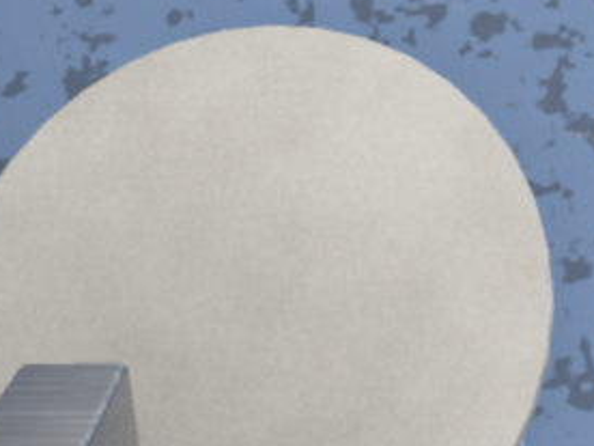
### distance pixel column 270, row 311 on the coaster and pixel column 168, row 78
1.6 inches

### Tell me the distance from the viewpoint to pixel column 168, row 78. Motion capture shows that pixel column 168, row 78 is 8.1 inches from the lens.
8.1 inches

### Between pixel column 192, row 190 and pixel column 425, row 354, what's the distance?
1.7 inches

